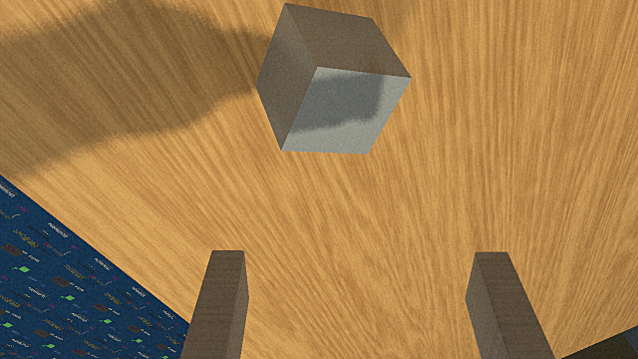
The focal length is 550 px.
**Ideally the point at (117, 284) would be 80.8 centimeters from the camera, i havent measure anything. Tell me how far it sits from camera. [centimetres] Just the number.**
171.3

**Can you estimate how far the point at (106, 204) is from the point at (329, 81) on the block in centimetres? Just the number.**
15.3

